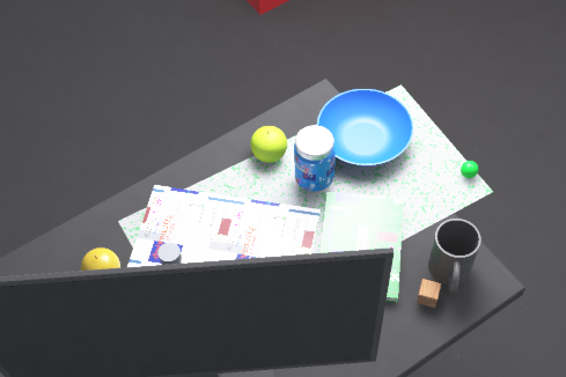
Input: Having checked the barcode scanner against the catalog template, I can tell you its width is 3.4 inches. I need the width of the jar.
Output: about 2.6 inches
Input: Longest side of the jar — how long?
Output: about 4.5 inches
